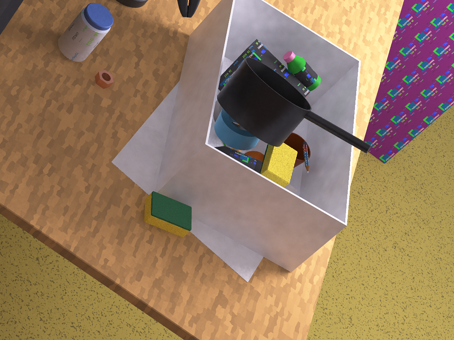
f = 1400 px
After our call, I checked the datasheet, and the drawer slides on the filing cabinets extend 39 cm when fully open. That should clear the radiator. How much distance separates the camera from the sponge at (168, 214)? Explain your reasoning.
Physical size ≈ 11.7 cm
Edge pixels: (144, 204), (191, 223)
Apparent size = sqrt((191 - 144)^2 + (223 - 204)^2) = 51 px
Distance = focal length * physical size / apparent size = 1400 * 11.7 / 51 = 321.2 cm
